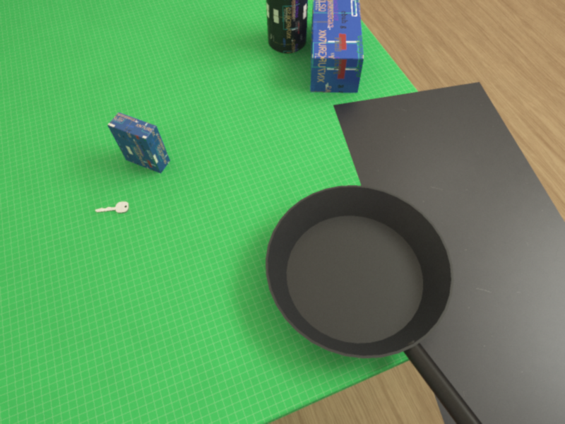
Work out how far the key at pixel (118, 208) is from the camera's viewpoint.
Approximately 65.2cm
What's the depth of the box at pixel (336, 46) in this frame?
Approximately 72.1cm
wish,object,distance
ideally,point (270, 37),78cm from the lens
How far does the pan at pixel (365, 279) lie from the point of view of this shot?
Approximately 58.7cm
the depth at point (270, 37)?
Approximately 80.8cm
